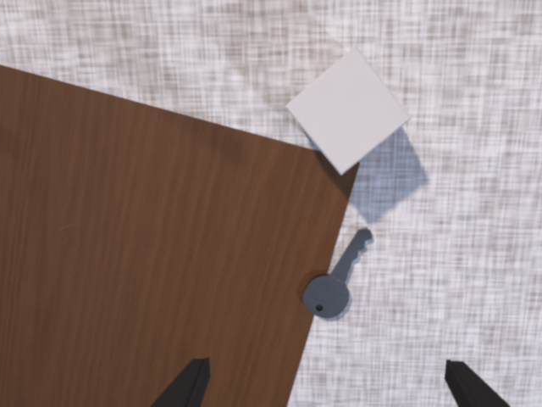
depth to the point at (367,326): 250 mm
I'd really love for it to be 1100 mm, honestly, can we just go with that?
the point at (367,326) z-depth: 250 mm
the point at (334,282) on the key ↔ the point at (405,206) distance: 57 mm
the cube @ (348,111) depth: 184 mm
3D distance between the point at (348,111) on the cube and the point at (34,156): 169 mm
